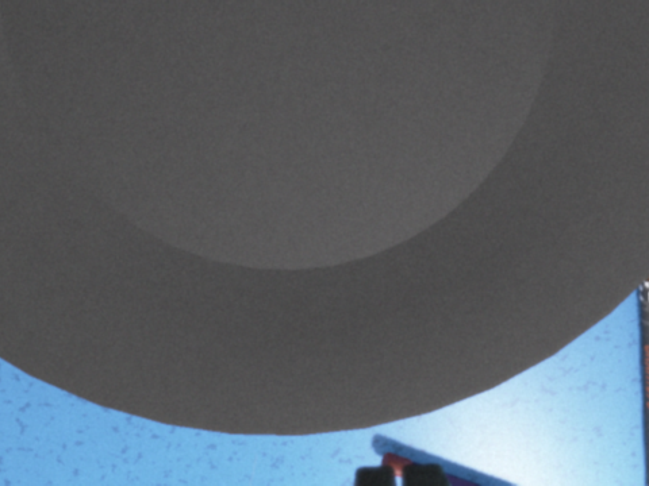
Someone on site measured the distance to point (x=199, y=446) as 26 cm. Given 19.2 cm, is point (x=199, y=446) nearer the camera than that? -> Nope
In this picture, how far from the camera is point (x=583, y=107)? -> 19.3 cm
